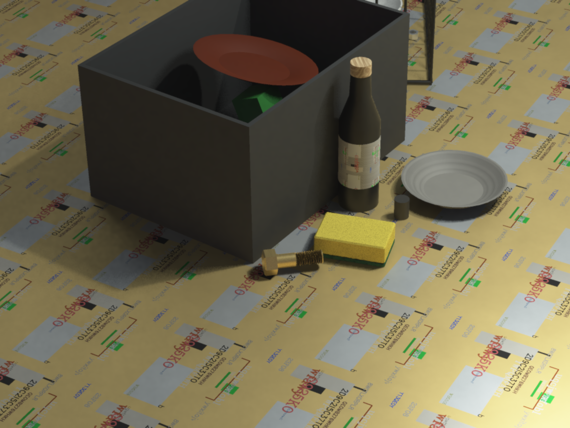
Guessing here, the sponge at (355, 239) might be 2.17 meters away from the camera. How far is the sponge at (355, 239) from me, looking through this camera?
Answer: approximately 2.06 meters
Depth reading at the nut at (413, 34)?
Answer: approximately 2.61 meters
